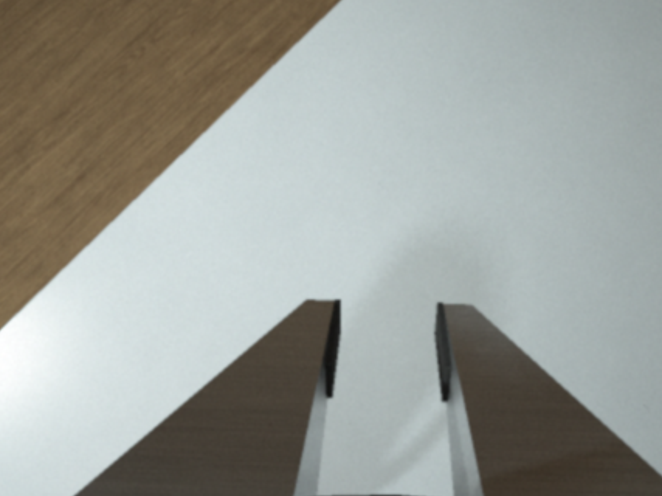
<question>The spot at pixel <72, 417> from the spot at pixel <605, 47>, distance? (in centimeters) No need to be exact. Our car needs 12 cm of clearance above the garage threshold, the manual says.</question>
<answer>44 cm</answer>
